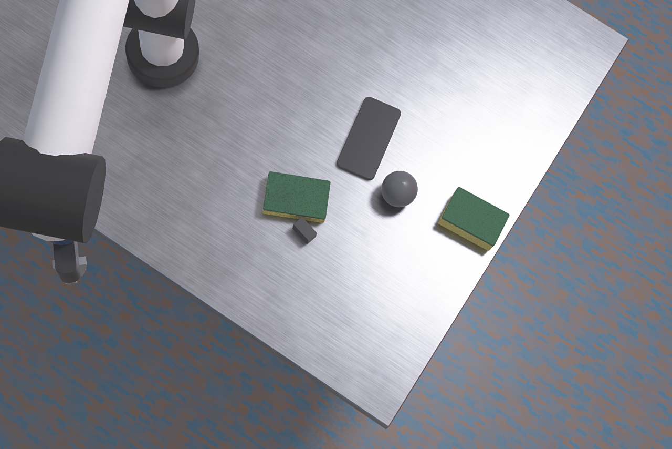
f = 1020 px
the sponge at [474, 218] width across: 0.08 m
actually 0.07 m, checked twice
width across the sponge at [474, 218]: 0.07 m
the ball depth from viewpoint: 1.62 m
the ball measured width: 0.06 m
